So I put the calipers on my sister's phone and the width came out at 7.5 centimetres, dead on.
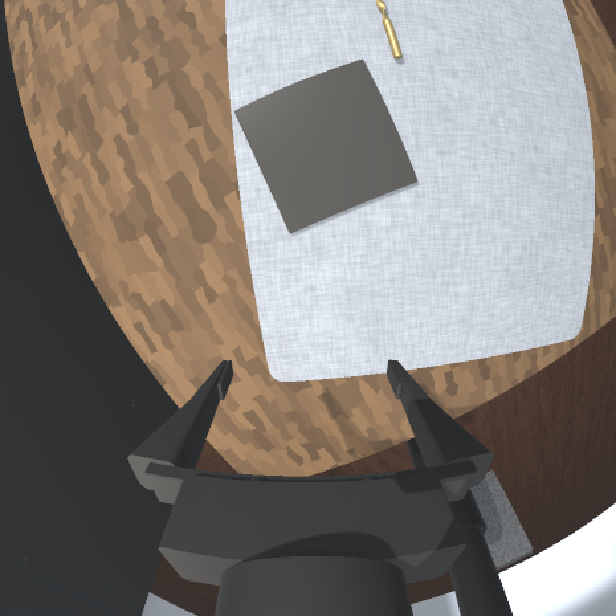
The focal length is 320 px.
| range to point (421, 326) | 26.8 centimetres. |
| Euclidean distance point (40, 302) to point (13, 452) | 20.7 centimetres. |
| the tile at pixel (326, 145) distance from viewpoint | 21.5 centimetres. |
